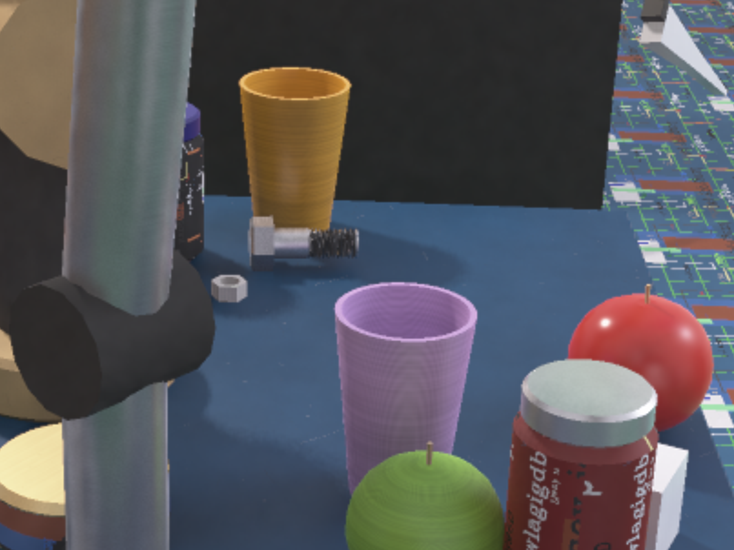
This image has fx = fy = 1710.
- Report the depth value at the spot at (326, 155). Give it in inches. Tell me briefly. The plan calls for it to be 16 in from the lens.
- 44.4 in, roughly.
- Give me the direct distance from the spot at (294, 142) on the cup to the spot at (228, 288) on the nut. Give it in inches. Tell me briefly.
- About 4.8 in, straight-line.
